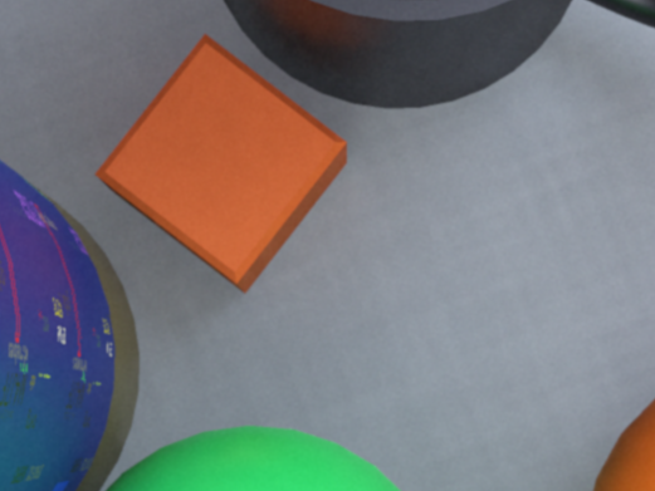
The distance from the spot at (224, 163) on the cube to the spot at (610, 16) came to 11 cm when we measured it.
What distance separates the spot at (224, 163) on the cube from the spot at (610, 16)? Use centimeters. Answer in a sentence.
I get 11 cm.
